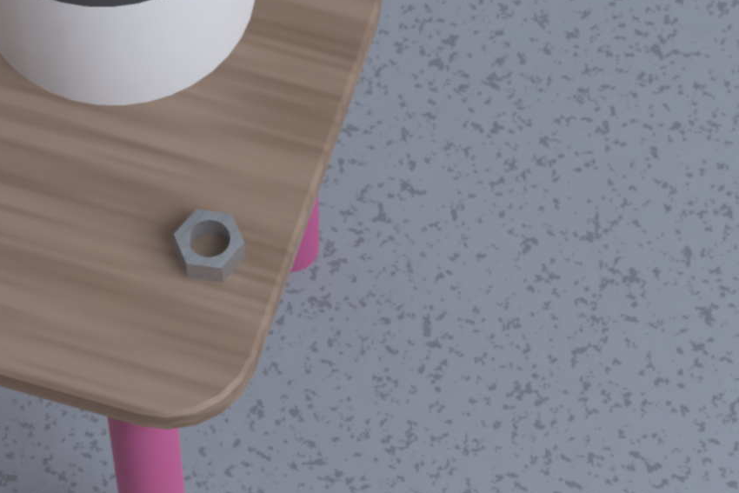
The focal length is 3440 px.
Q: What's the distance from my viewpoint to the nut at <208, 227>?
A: 71.3 cm.
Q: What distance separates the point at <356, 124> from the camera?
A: 88.5 cm.
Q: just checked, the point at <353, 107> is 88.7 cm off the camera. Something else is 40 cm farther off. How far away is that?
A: 128.7 cm.
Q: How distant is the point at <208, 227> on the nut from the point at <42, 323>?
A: 4 cm.
